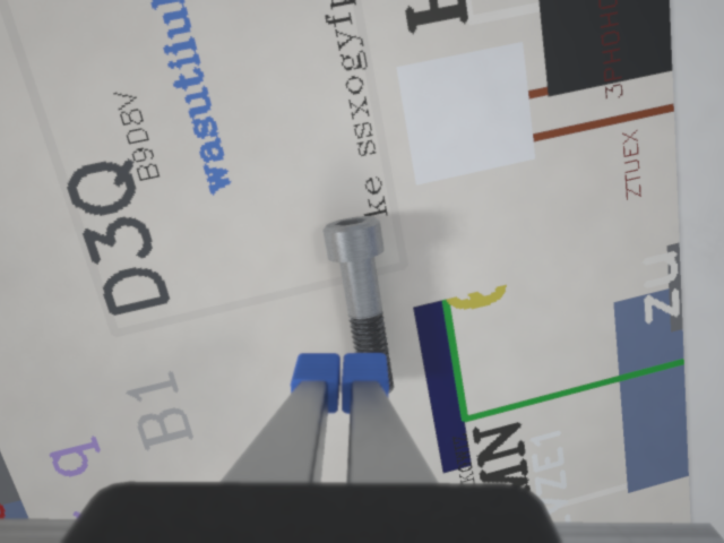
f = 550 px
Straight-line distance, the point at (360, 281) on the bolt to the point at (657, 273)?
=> 0.156 meters.
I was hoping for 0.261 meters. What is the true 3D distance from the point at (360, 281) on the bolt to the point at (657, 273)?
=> 0.156 meters.
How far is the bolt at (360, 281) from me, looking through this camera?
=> 0.234 meters.
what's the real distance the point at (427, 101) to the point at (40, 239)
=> 0.174 meters.
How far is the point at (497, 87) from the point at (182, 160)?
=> 0.14 meters.
